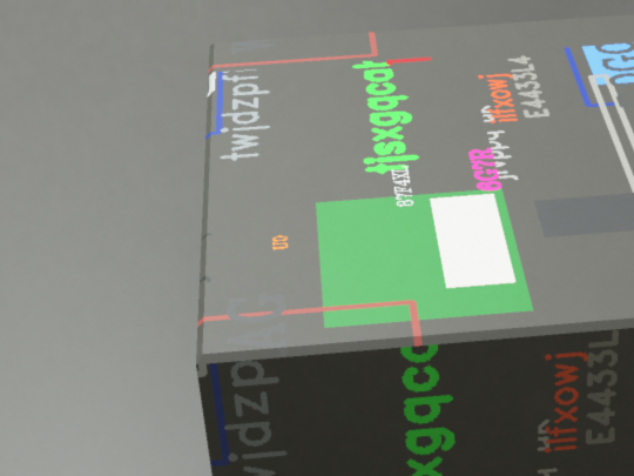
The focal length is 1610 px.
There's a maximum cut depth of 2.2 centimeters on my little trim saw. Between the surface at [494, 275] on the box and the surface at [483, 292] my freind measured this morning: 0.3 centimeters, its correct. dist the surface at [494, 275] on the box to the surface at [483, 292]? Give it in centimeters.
0.3 centimeters

